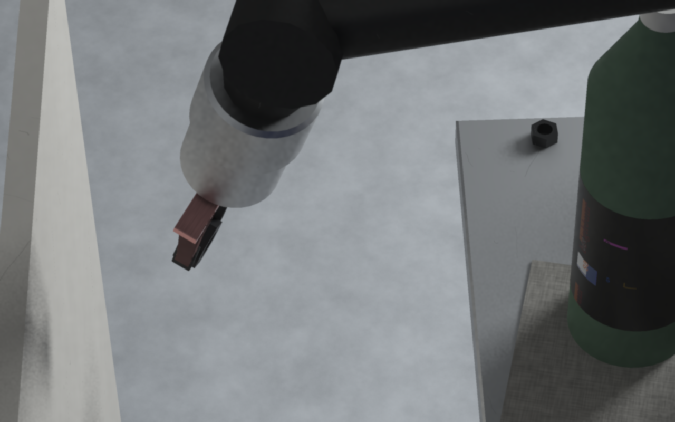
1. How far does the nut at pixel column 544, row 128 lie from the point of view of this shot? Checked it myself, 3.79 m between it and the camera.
3.79 m
